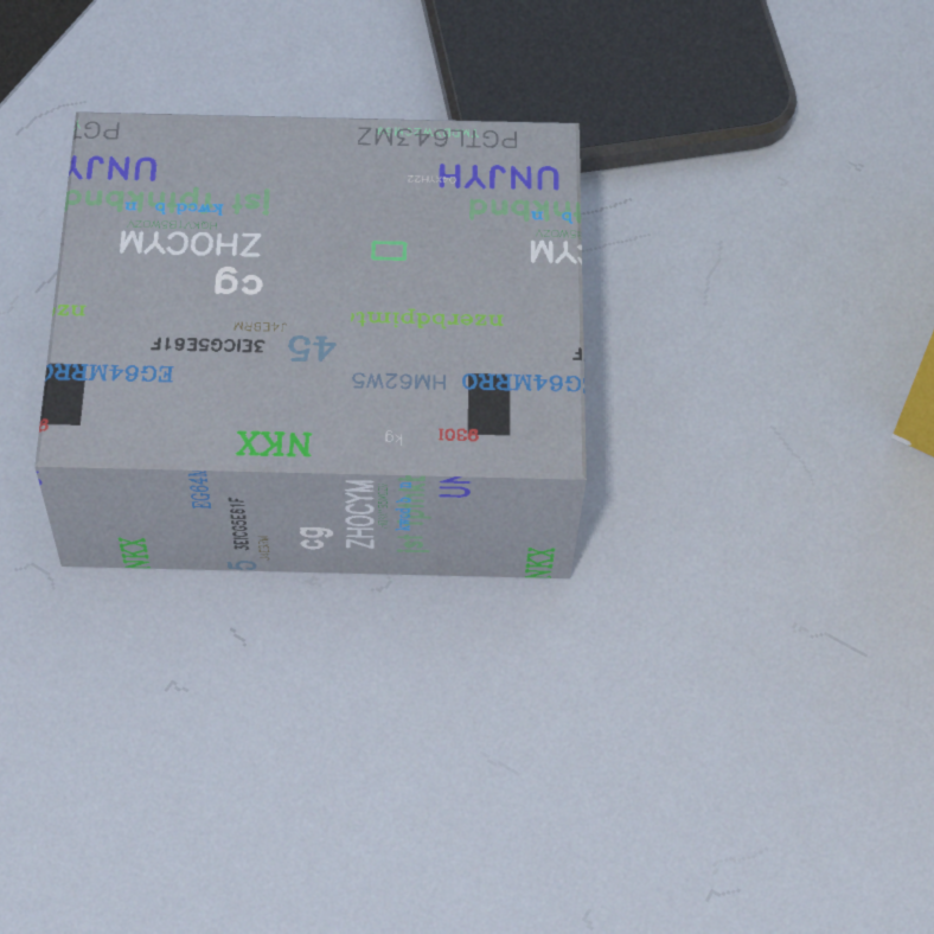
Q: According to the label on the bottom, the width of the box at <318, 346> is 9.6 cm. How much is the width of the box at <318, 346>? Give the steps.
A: Actual span ≈ 9.6 cm (your figure)
So the width is 9.6 cm.
